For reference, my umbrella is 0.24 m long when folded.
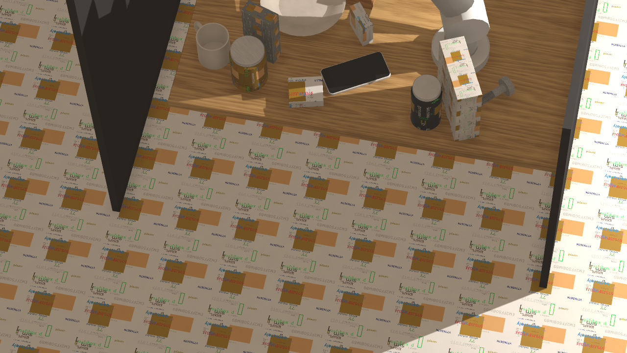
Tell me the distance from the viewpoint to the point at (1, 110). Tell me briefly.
Close to 6.02 m.
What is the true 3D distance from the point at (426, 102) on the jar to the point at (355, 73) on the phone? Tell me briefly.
0.26 m
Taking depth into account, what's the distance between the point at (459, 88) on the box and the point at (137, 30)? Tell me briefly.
Approximately 1.02 m.
